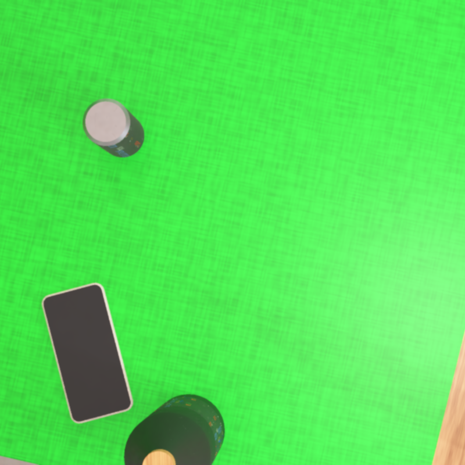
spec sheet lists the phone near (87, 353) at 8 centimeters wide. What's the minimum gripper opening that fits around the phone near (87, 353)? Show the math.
Actual size = 8.0 cm (from the question)
There's nothing to calculate: the width is 8.0 cm.
